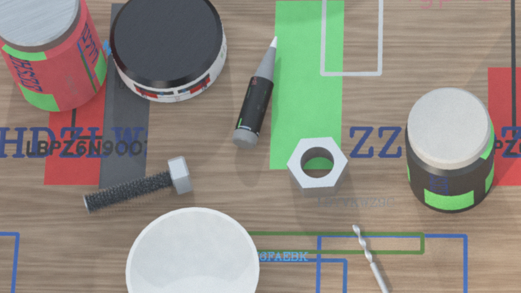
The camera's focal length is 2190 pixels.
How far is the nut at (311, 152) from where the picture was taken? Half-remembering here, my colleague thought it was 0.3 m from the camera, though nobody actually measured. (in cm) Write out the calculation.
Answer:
Physical size: about 4.4 cm
Edge pixels: (287, 169), (348, 165)
Size in the image = sqrt((348 - 287)^2 + (169 - 165)^2) = 61 px
Depth = focal length * physical size / size in the image = 2190 * 4.4 / 61 = 158.0 cm
